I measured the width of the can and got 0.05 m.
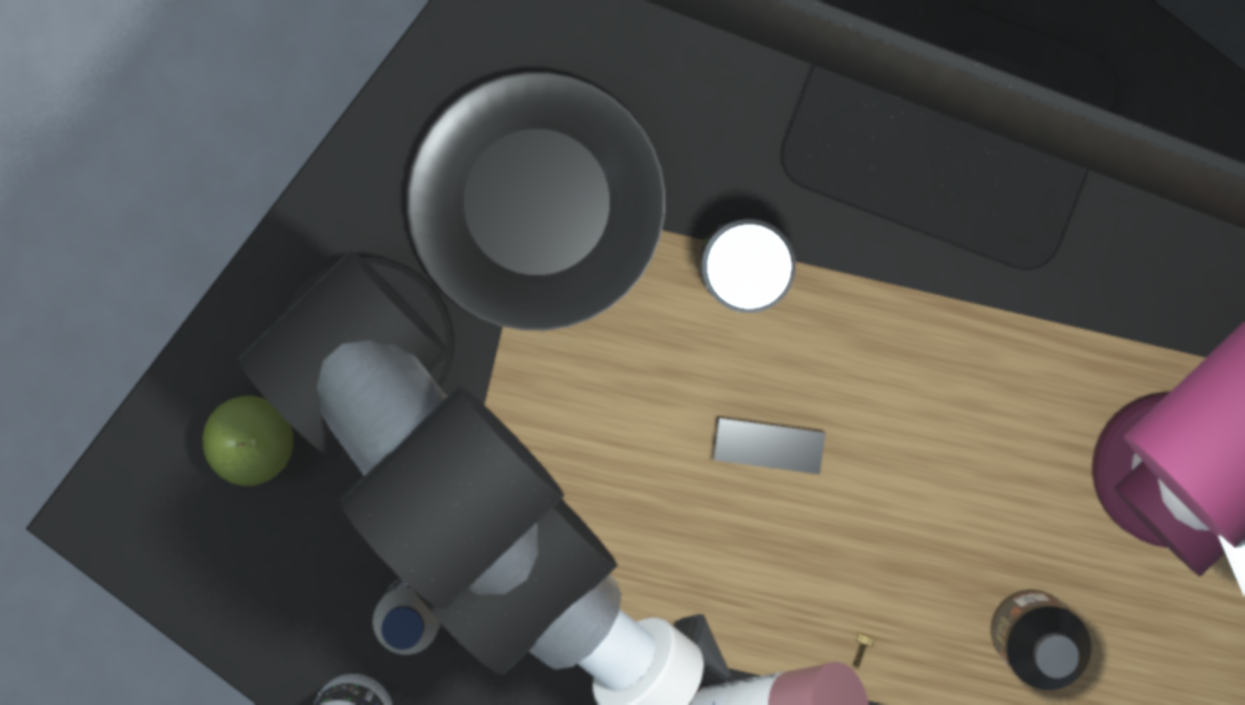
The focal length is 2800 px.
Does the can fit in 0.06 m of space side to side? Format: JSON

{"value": true}

